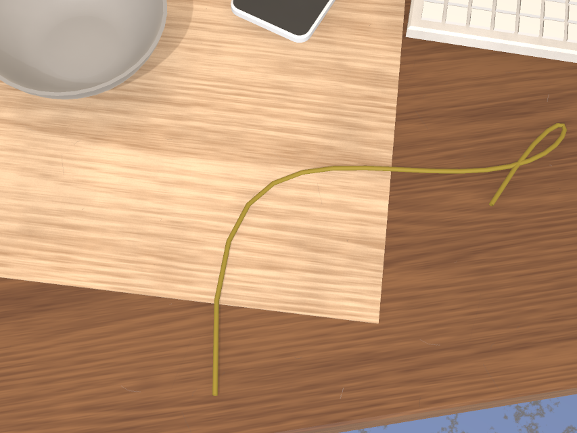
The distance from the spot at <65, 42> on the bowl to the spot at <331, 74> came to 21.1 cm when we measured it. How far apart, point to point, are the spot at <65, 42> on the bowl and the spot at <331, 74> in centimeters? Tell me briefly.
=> According to the information above, 21.1 cm.
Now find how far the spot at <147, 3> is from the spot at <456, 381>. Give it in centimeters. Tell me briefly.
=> I get 36.5 cm.
